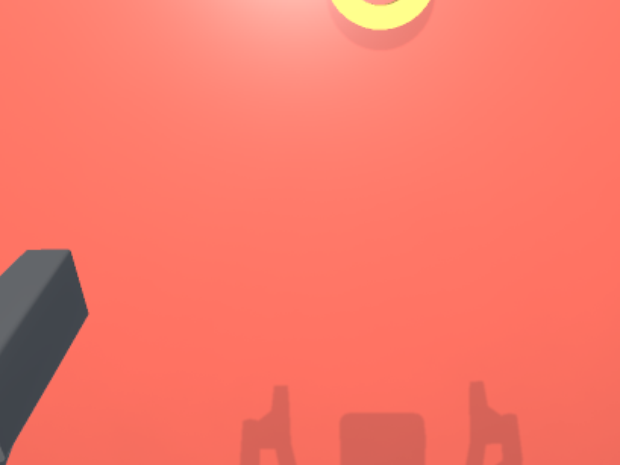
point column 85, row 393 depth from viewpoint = 42.6 centimetres
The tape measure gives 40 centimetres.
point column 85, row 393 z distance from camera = 40 centimetres
